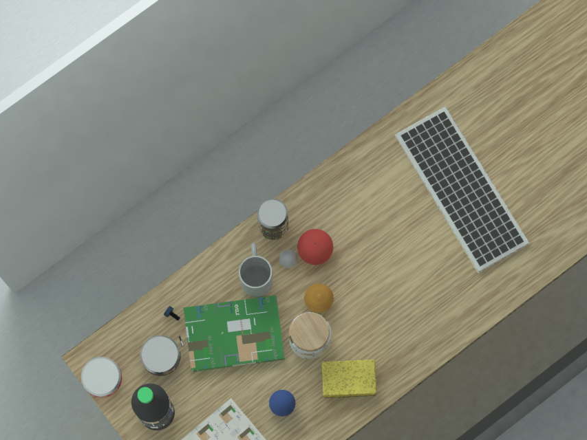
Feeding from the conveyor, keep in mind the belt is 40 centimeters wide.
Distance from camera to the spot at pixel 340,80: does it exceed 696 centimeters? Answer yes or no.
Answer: no
